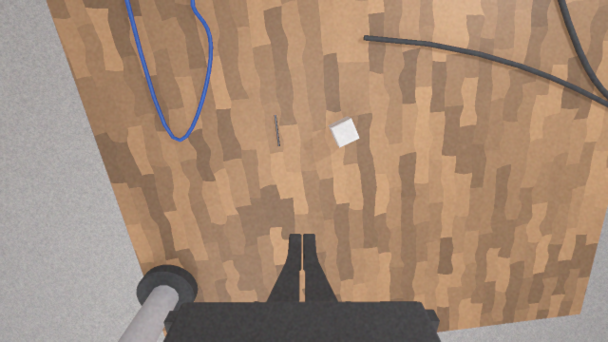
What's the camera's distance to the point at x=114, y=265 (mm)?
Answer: Approx. 1443 mm.
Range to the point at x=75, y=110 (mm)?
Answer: Approx. 1199 mm.
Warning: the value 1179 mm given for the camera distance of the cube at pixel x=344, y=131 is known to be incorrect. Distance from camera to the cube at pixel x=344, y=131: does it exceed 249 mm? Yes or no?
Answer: Yes.
